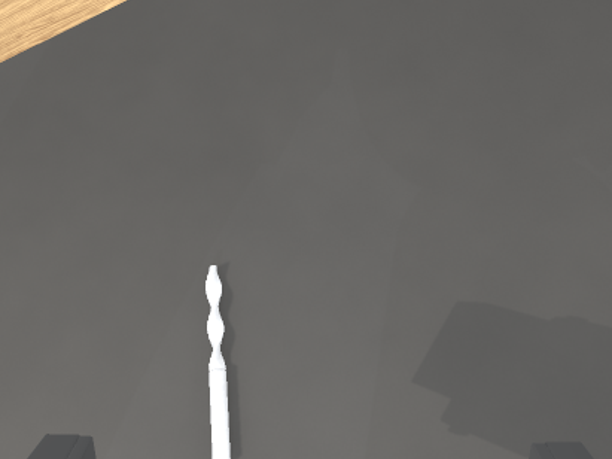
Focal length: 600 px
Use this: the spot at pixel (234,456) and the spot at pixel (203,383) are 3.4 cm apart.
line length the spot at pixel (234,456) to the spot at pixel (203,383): 3.4 cm
